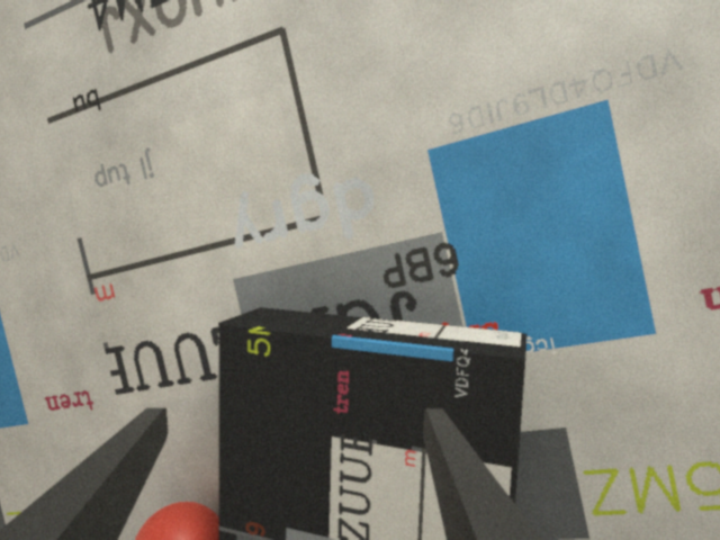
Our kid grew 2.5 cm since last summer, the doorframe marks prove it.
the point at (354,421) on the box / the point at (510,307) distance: 7.5 cm
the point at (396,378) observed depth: 19.1 cm
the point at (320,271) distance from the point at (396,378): 6.5 cm
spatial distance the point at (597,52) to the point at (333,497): 19.1 cm
